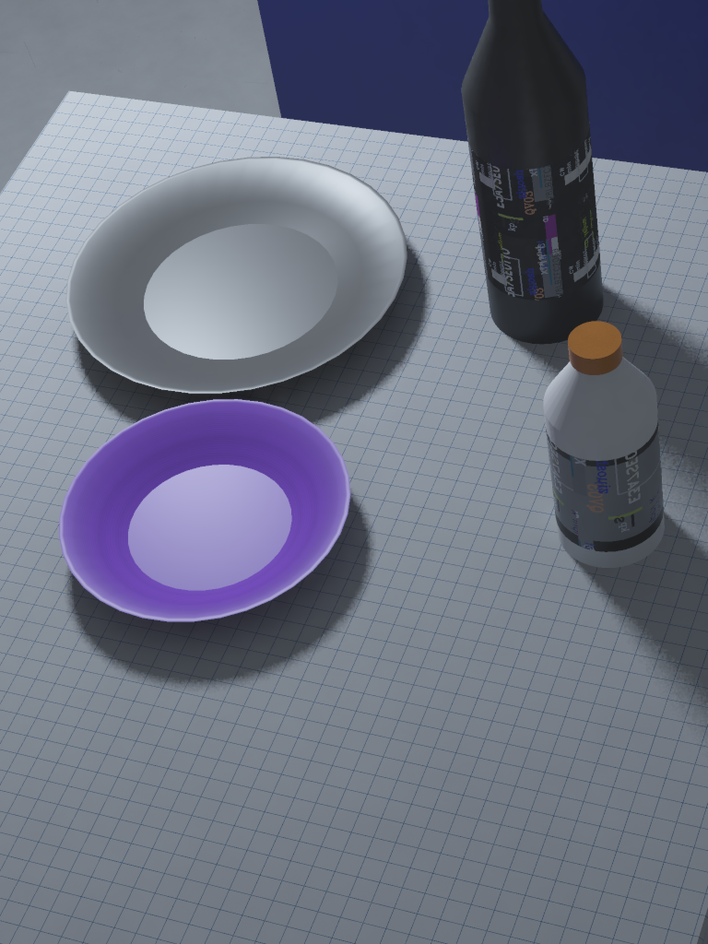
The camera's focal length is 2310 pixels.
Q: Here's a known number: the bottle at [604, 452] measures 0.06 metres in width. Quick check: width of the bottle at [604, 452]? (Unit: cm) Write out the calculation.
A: Physical span ~ 6.0 cm, as given
So the width is 6.0 cm.
